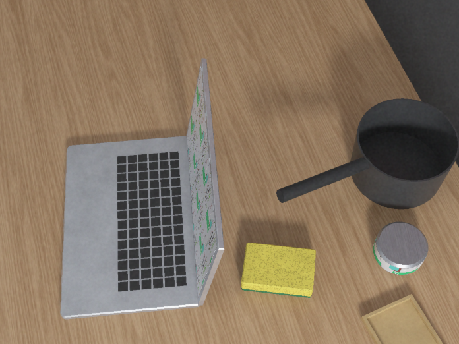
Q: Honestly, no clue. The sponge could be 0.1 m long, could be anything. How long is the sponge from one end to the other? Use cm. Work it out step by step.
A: Depth: about 100.9 cm
Edge pixels: (243, 266), (313, 273)
Size in pixels = sqrt((313 - 243)^2 + (273 - 266)^2) = 70 px
Focal length: about 630 px
Physical size = depth * size in pixels / focal length = 100.9 * 70 / 630 = 11.2 cm
